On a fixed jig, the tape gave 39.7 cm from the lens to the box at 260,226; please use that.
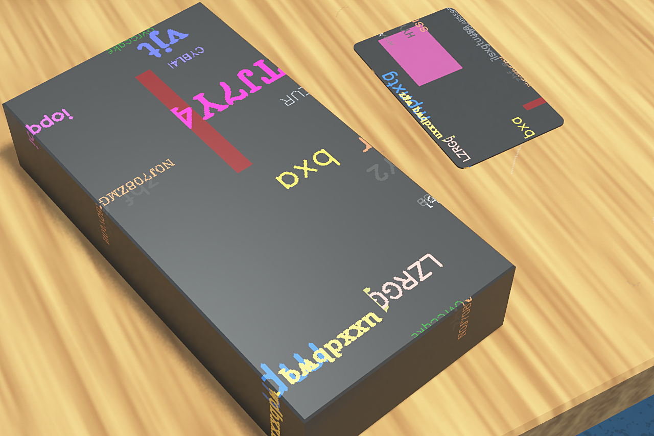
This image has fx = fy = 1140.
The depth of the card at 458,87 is 49.3 cm.
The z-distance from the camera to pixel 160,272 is 38.5 cm.
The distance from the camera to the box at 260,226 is 39.7 cm.
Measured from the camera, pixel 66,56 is 50.4 cm away.
